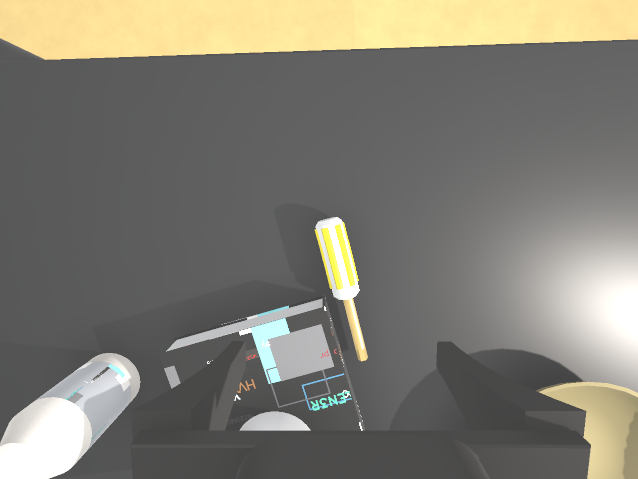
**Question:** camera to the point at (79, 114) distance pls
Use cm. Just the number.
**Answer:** 27.7

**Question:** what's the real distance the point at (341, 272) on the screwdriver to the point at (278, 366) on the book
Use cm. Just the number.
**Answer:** 8.4

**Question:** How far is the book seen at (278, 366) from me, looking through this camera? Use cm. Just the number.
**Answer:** 27.2

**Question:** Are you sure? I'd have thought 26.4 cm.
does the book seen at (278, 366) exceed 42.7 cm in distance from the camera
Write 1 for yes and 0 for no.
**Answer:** 0

